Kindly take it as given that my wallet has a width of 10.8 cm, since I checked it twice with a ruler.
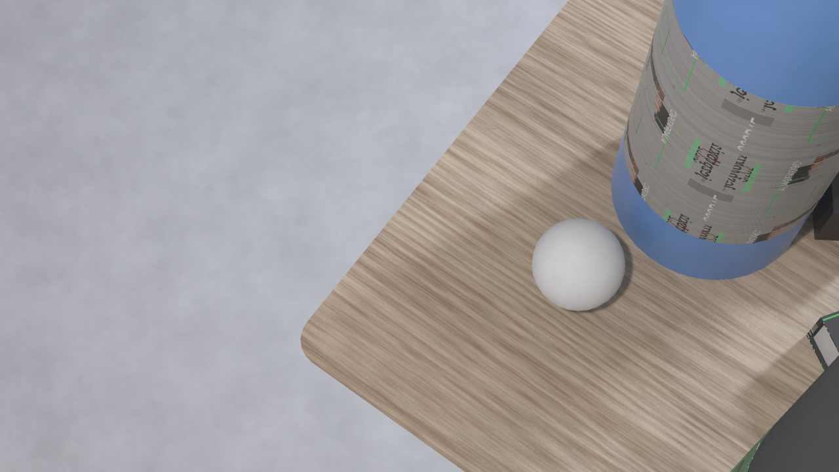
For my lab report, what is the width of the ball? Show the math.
Depth ≈ 54.6 cm
Endpoints: (534, 249), (622, 279)
Size in pixels = √((622 − 534)² + (279 − 249)²) = 93 px
Focal length ≈ 1290 px
True size = depth × size in pixels / focal length = 54.6 × 93 / 1290 = 3.9 cm
